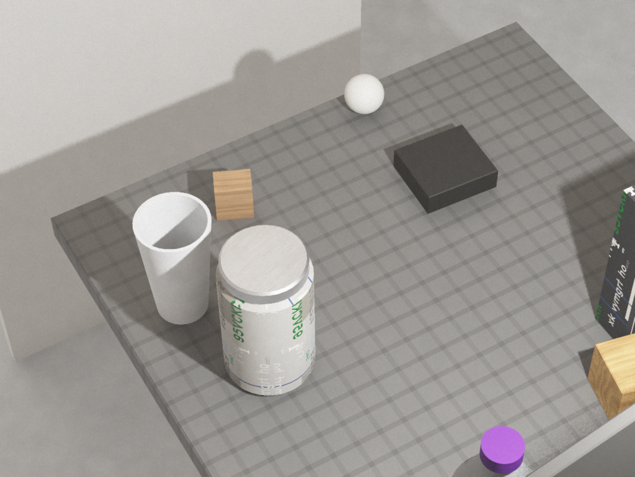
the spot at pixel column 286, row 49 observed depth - 1.96 m
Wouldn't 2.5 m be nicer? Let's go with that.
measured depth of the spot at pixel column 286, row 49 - 1.96 m
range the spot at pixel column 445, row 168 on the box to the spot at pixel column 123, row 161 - 0.63 m
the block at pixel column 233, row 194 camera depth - 1.41 m
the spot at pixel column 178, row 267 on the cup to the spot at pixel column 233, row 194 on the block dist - 0.15 m
